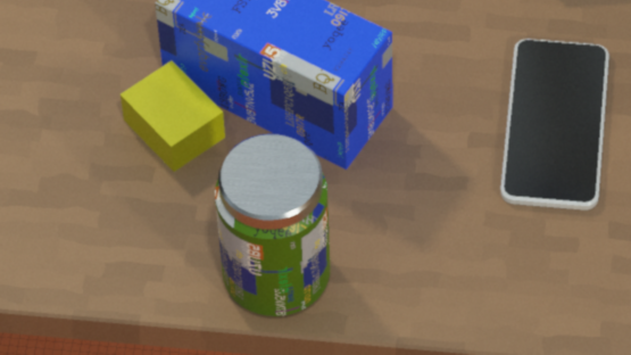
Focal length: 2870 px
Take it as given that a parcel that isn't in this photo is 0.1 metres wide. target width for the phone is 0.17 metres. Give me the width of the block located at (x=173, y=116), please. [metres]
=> The width across the block located at (x=173, y=116) works out to 0.07 metres.
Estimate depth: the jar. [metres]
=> The z-distance from the camera to the jar is 1.87 metres.
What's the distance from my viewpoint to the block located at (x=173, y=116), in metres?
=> Along the camera's viewing axis, the block located at (x=173, y=116) is 2.02 metres out.
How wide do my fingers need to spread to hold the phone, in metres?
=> For the phone, the width is 0.07 metres.
